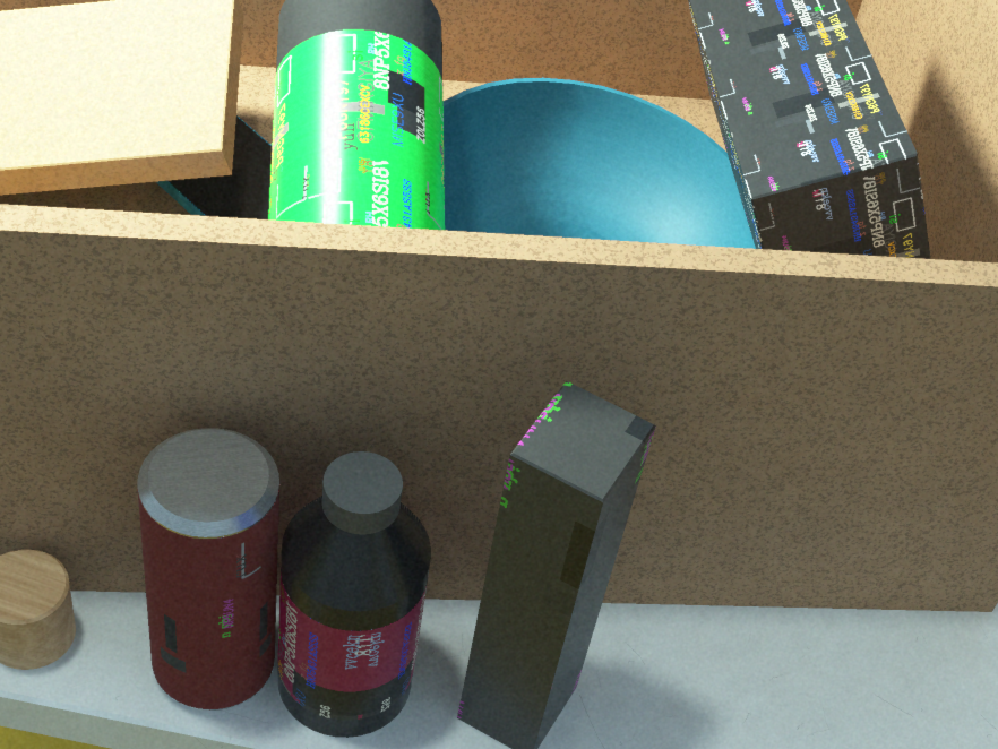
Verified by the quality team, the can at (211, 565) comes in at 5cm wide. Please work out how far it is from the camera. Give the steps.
Actual size ≈ 5.0 cm (given)
Edges: (144, 569), (276, 569)
Apparent size = 276 − 144 = 132 px
Focal length ≈ 1590 px
Distance from the camera = focal length × actual size / apparent size = 1590 × 5.0 / 132 = 60.2 cm
